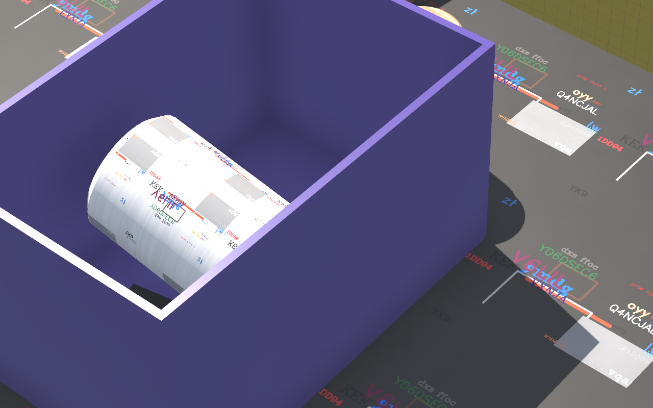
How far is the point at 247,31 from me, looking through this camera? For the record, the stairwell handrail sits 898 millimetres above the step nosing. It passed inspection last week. About 1254 millimetres.
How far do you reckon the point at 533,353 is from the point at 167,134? About 274 millimetres.
